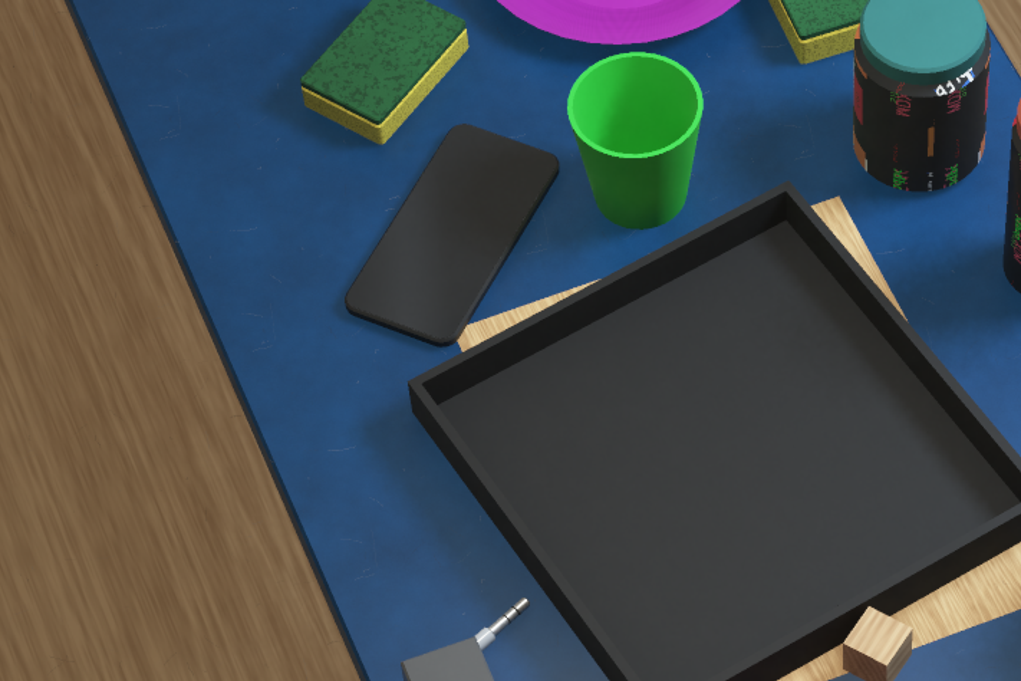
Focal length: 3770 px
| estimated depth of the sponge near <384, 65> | 234 centimeters |
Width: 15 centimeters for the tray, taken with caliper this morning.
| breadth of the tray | 15 centimeters |
